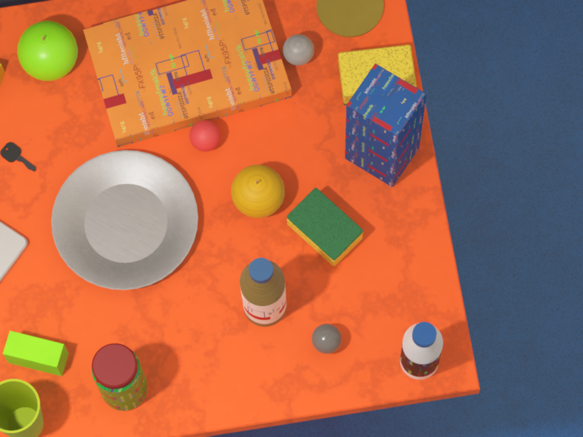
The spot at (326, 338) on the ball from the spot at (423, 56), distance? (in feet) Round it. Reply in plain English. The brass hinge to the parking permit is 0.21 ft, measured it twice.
It's about 4 ft.
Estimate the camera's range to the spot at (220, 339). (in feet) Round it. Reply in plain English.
Close to 9 ft.
